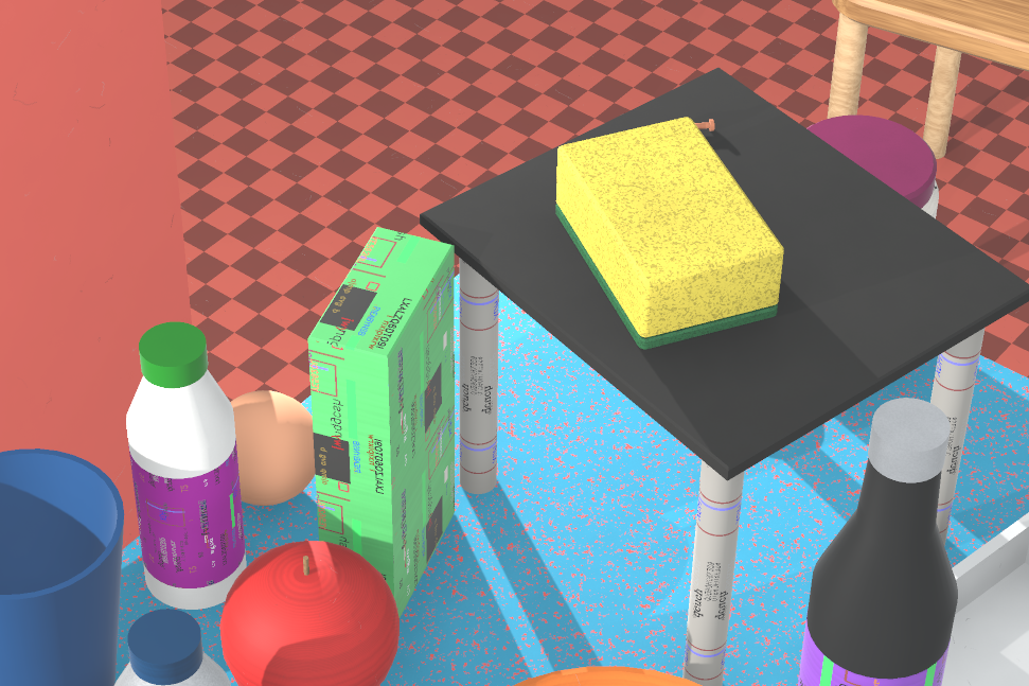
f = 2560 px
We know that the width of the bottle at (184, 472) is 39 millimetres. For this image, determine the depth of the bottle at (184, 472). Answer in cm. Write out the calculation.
Physical size: about 3.9 cm (your figure)
Endpoints: (131, 470), (238, 460)
Size in the image = sqrt((238 - 131)^2 + (470 - 460)^2) = 107 px
Distance from the camera = focal length * physical size / size in the image = 2560 * 3.9 / 107 = 93.3 cm
